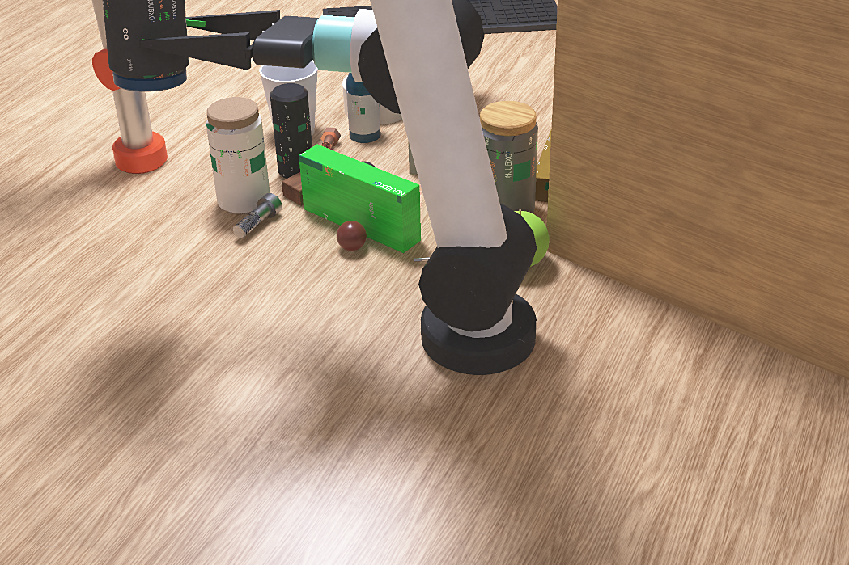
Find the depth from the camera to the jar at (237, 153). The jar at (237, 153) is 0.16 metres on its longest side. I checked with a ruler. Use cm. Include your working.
Real size ≈ 16.0 cm (your figure)
Opposite edges: (230, 97), (246, 212)
Apparent size = sqrt((246 - 230)^2 + (212 - 97)^2) = 116 px
Focal length ≈ 1160 px
Distance = focal length * real size / apparent size = 1160 * 16.0 / 116 = 160.0 cm
